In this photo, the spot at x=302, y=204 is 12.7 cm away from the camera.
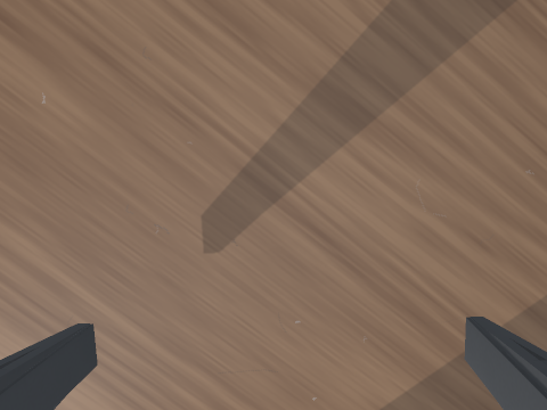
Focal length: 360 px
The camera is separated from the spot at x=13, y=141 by 13.1 cm.
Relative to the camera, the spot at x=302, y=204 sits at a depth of 12.7 cm.
